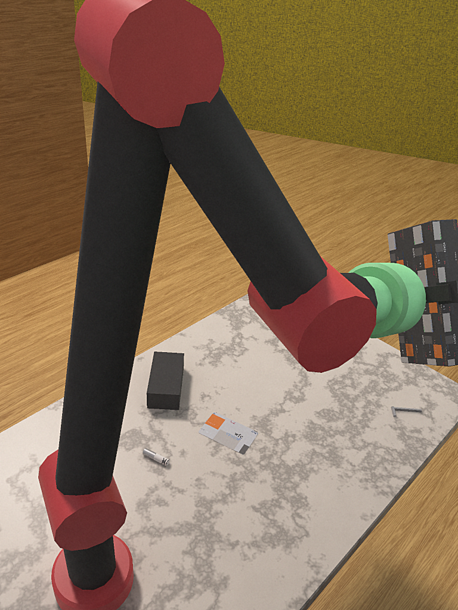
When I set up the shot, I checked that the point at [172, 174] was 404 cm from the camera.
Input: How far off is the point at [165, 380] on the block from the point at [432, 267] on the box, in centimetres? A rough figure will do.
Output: 57
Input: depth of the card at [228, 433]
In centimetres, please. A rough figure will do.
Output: 104
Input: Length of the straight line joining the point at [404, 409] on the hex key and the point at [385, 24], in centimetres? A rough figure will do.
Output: 397
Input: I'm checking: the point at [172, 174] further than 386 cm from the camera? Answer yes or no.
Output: yes
